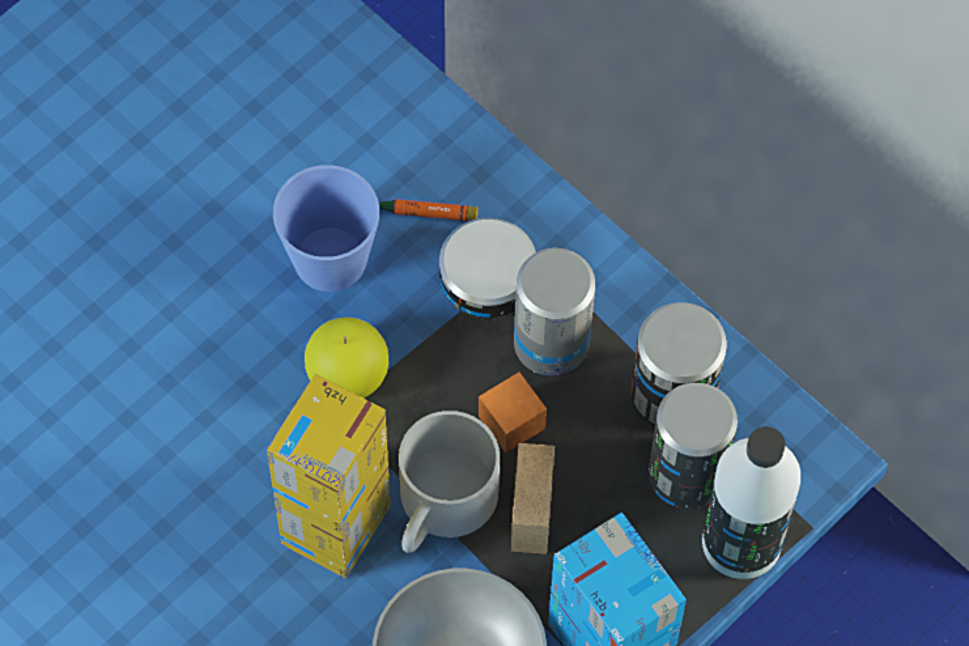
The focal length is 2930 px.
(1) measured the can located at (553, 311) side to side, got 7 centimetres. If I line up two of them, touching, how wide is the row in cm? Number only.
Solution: 14
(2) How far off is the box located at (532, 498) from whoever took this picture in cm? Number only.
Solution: 270
